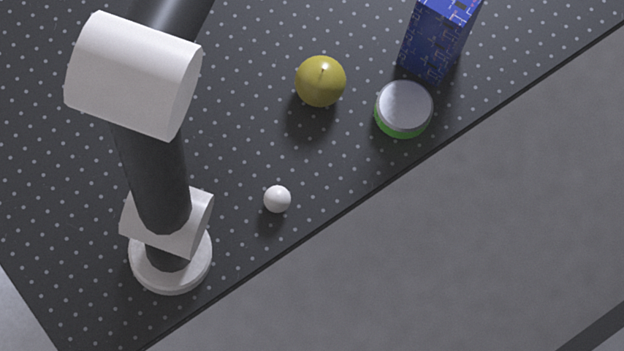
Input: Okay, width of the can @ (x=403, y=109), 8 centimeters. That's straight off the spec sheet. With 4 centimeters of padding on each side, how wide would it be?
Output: 16 centimeters
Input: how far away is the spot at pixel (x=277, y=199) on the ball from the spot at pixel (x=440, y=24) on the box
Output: 32 centimeters
